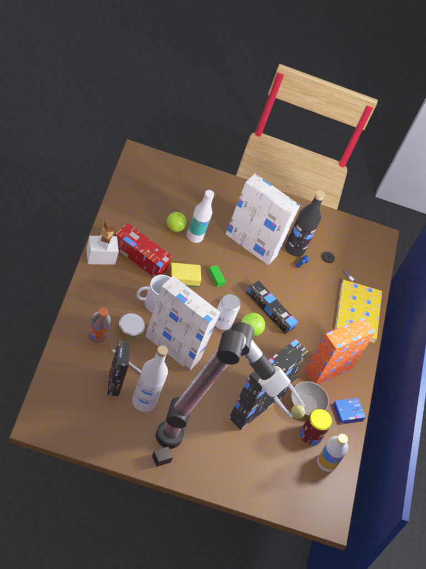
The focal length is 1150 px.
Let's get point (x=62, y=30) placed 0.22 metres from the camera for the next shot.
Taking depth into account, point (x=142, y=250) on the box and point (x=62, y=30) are 2.21 metres apart.
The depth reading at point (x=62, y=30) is 5.65 metres.
